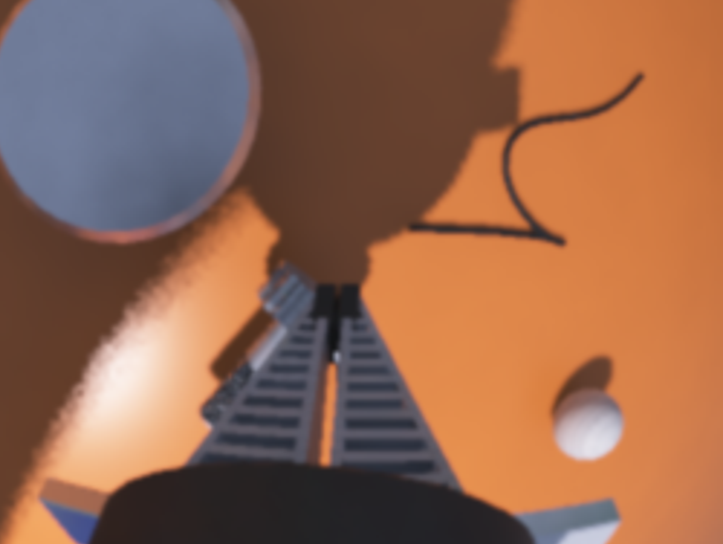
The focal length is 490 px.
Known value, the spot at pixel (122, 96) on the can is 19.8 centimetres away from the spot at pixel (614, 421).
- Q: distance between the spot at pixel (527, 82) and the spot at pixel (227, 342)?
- It comes to 12.7 centimetres.
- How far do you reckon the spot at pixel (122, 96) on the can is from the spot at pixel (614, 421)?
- That's given as 19.8 centimetres.
